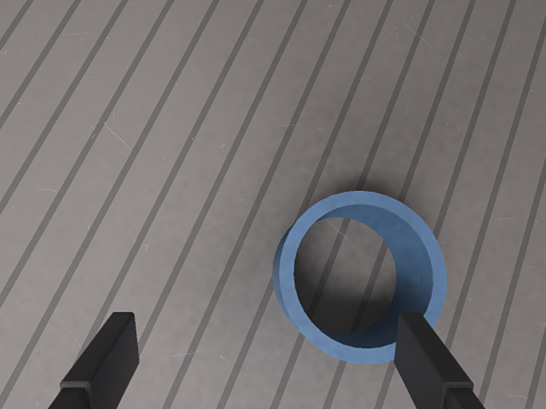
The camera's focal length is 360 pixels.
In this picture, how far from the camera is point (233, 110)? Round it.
26 cm.

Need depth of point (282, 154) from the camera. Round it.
25 cm.

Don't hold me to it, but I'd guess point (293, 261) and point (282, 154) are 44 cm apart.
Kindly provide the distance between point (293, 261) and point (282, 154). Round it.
9 cm.

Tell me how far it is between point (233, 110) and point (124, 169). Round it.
9 cm.

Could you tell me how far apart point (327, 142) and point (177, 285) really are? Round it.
14 cm.

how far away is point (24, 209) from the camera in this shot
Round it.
23 cm.

